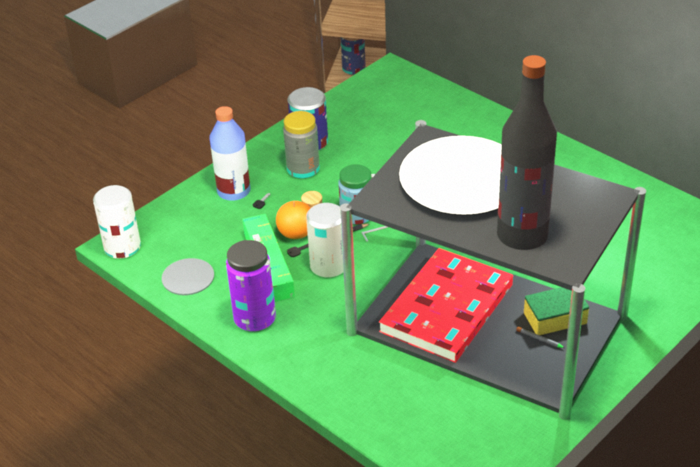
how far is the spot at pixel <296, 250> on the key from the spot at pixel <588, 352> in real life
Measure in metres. about 0.56 m
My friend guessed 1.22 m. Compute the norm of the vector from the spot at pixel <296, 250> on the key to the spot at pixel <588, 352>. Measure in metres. about 0.56 m
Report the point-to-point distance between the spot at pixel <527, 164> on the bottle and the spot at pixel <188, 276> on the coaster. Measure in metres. about 0.74 m
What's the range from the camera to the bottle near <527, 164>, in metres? about 1.72 m
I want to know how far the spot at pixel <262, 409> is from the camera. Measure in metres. about 3.09 m
